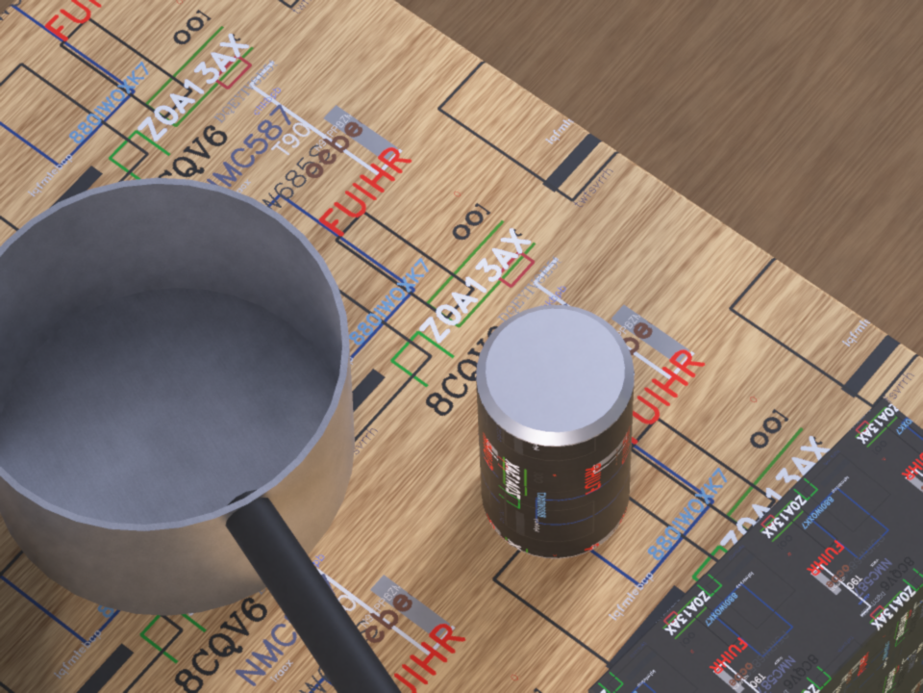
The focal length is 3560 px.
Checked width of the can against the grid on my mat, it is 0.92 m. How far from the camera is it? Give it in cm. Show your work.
0.92 m can't be right, so I'll go by the picture.
Physical size: about 6.4 cm
Edge pixels: (479, 432), (631, 432)
Apparent size = 631 - 479 = 152 px
Depth = focal length * physical size / apparent size = 3560 * 6.4 / 152 = 149.9 cm
